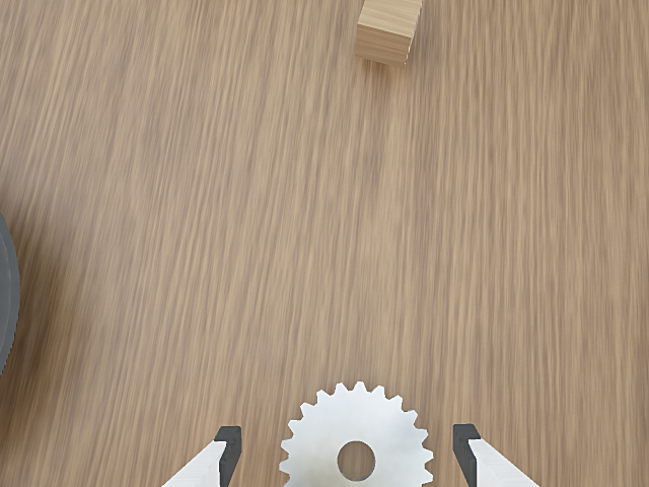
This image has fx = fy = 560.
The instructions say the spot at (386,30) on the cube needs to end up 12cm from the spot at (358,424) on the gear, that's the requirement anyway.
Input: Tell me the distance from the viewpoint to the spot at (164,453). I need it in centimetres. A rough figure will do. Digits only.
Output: 21
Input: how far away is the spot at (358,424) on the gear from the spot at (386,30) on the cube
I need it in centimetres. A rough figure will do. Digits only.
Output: 15
